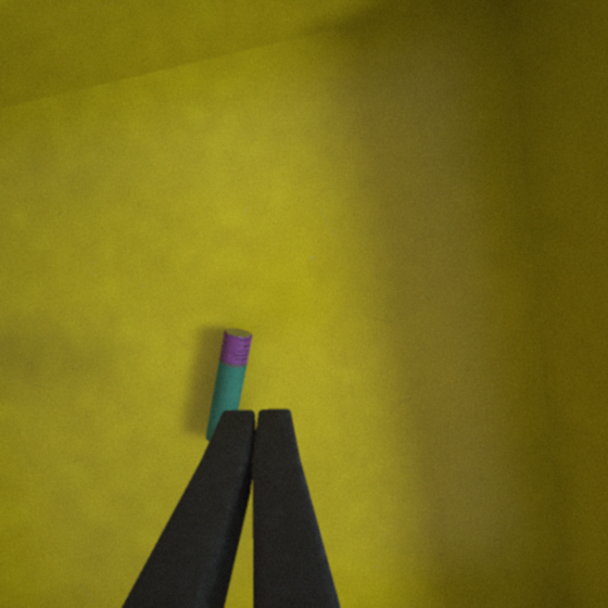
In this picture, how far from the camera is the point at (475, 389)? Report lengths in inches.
6.5 inches.
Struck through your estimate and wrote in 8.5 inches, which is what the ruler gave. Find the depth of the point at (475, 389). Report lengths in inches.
8.5 inches.
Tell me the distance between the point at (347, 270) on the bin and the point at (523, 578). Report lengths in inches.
8 inches.
